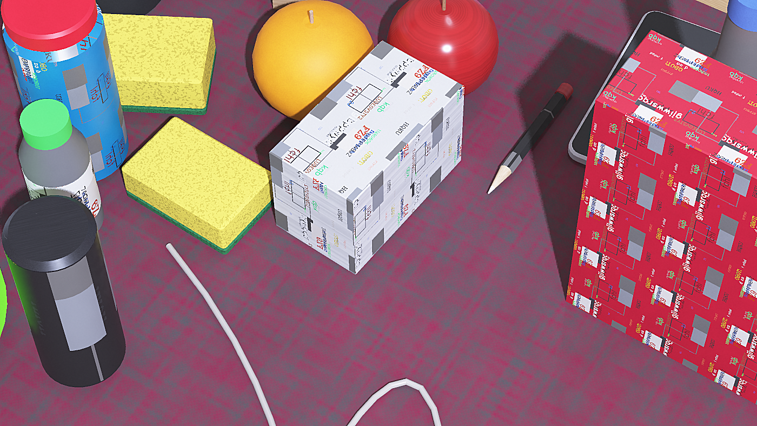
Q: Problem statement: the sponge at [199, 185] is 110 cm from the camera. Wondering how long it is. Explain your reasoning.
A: Distance = 110.0 cm (as stated)
Edge pixels: (141, 148), (258, 220)
Size in pixels = √((258 − 141)² + (220 − 148)²) = 137 px
Focal length ≈ 1670 px
True size = distance × size in pixels / focal length = 110.0 × 137 / 1670 = 9.0 cm
